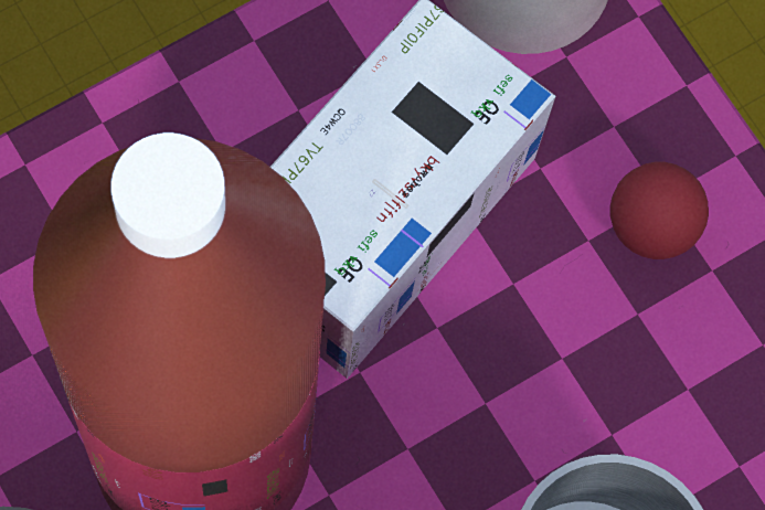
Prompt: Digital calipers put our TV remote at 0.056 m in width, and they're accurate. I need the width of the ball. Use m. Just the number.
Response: 0.039

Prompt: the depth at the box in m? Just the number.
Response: 0.834

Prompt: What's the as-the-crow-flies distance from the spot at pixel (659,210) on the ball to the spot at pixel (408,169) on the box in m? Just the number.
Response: 0.107

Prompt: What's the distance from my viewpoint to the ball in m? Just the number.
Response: 0.864

